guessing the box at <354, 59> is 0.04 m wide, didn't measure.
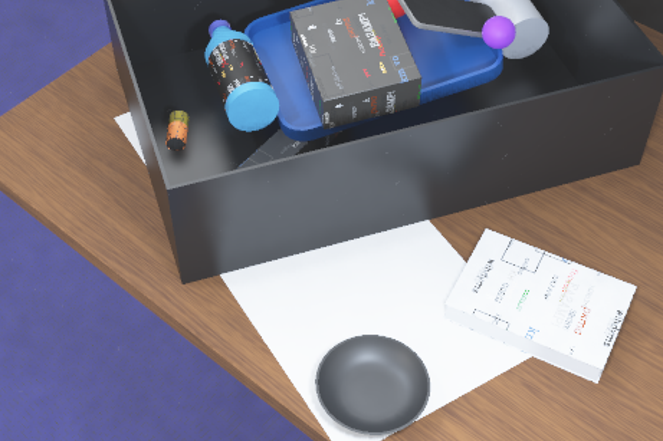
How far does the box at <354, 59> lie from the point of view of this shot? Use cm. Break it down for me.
True span ≈ 12.9 cm
Endpoints: (304, 71), (405, 46)
Span in the image = √((405 − 304)² + (71 − 46)²) = 104 px
Focal length ≈ 1080 px
Depth = focal length × true span / span in the image = 1080 × 12.9 / 104 = 134.0 cm
